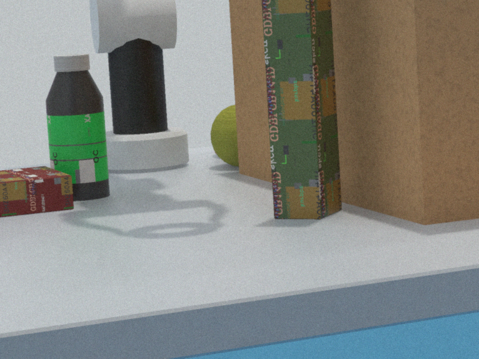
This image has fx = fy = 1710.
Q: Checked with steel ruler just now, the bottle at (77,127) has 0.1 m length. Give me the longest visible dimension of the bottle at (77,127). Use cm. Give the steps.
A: Real size = 10.0 cm (from the question)
There's nothing to calculate: the length is 10.0 cm.
